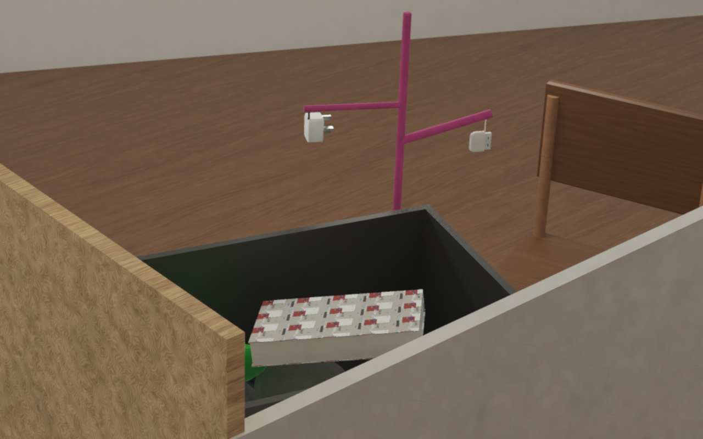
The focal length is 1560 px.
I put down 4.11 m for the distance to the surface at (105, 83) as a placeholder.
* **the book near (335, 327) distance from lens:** 2.09 m
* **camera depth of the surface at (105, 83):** 5.53 m
